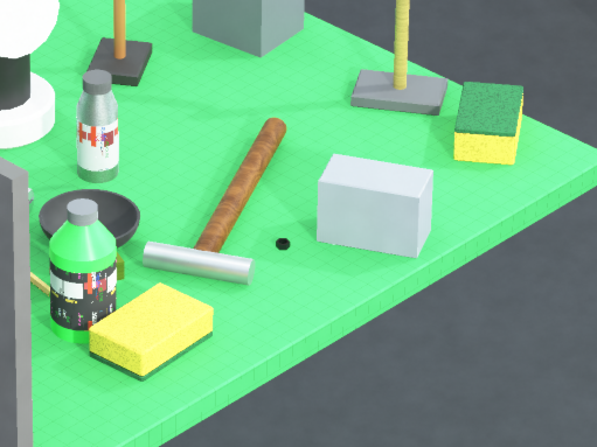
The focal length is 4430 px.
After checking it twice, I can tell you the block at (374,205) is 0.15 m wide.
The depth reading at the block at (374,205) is 5.87 m.
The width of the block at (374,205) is 0.15 m.
